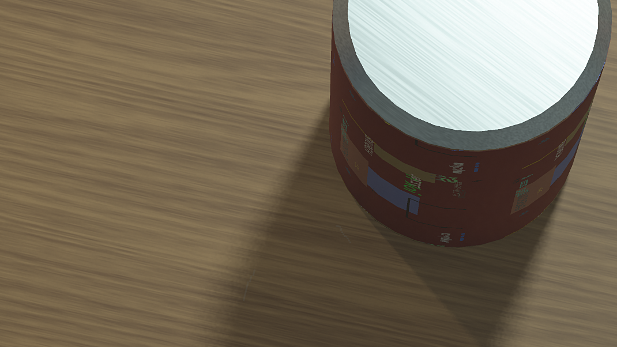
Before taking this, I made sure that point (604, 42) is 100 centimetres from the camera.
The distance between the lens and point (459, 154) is 99.7 centimetres.
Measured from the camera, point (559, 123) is 99.5 centimetres away.
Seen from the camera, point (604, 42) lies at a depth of 100 centimetres.
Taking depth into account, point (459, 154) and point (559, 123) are 3.6 centimetres apart.
